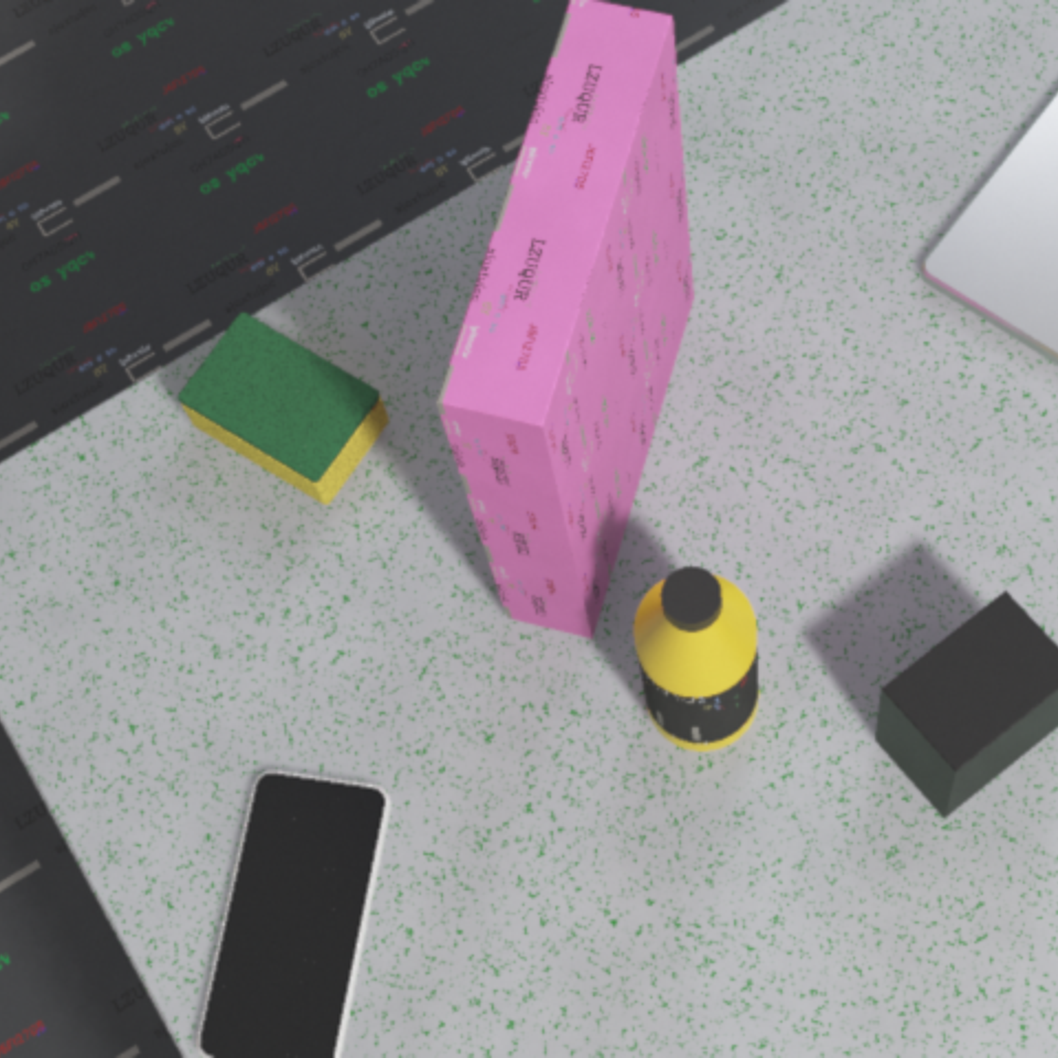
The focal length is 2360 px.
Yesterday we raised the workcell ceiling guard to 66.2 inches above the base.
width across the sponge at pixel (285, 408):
2.8 inches
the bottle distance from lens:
46.2 inches
